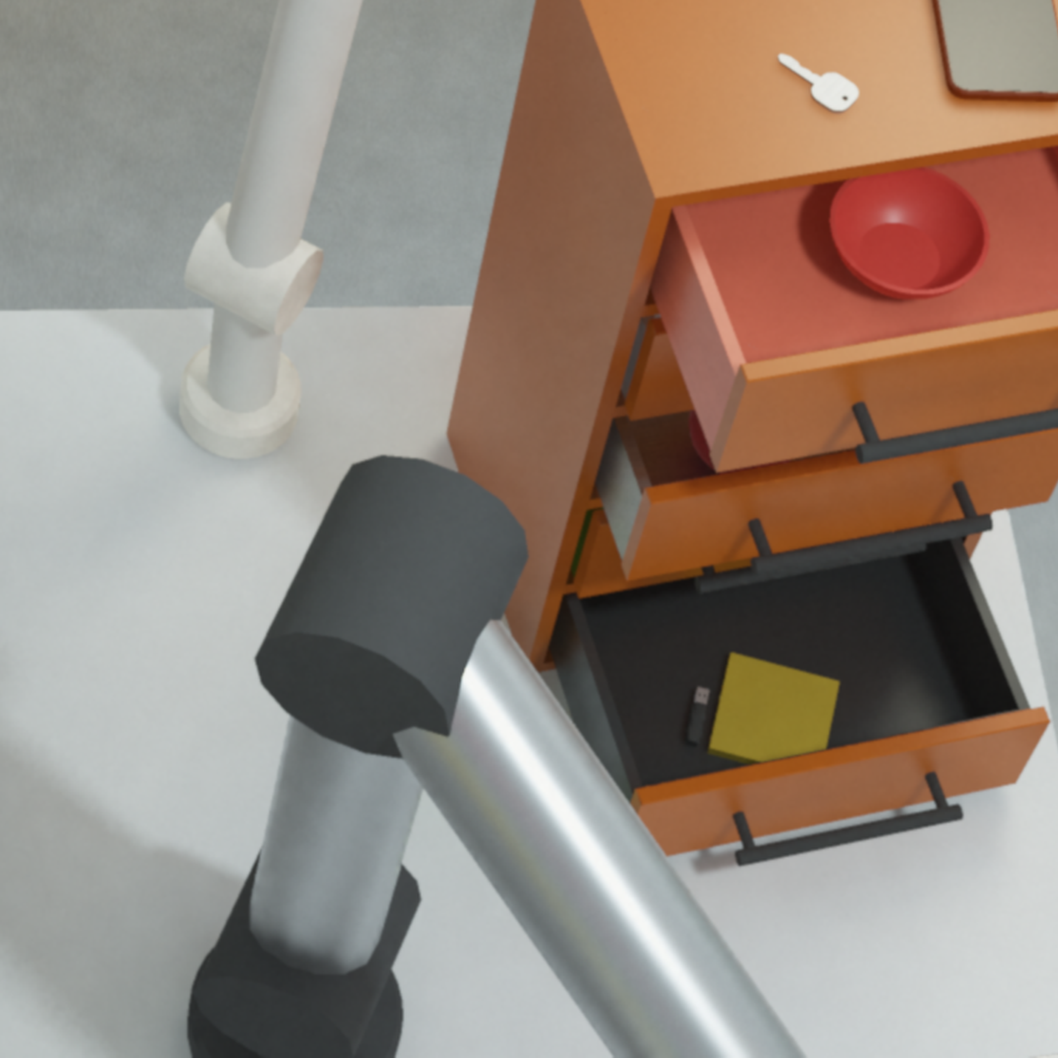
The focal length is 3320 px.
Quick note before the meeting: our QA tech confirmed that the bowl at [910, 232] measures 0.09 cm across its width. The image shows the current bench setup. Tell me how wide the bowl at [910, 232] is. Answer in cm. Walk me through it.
0.09 cm can't be right, so I'll go by the picture.
Depth ≈ 190.6 cm
Endpoints: (836, 247), (985, 223)
Apparent size = √((985 − 836)² + (247 − 223)²) = 151 px
Real size = depth × apparent size / focal length = 190.6 × 151 / 3320 = 8.7 cm
